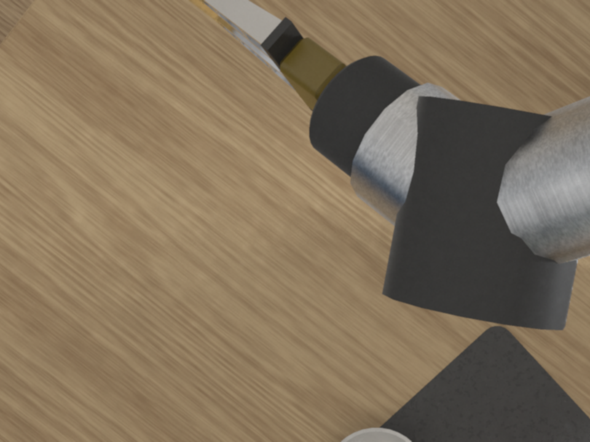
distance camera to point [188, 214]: 1.306 metres
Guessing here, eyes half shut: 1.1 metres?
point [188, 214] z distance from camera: 1.306 metres
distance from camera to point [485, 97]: 1.295 metres
